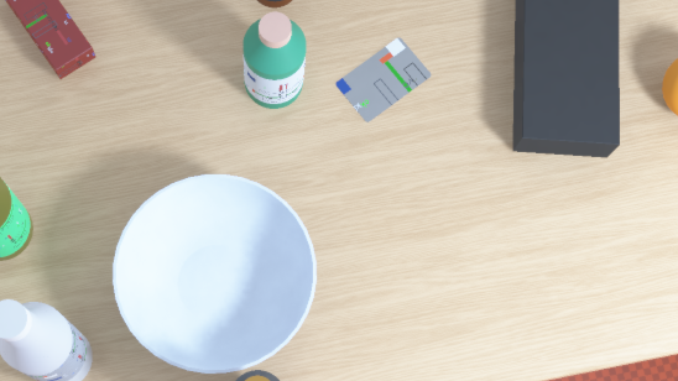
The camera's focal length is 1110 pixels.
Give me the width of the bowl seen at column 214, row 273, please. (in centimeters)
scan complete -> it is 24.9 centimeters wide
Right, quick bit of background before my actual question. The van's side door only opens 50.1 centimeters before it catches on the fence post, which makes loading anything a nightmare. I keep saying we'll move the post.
24.9
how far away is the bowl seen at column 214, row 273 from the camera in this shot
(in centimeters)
141.9
